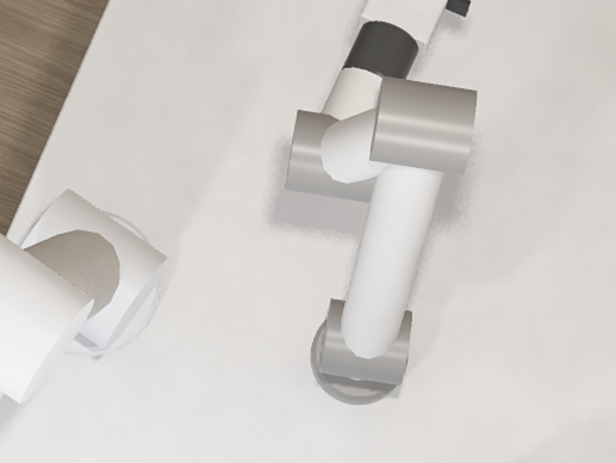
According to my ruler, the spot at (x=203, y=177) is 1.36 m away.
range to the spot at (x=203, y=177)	1.36 m
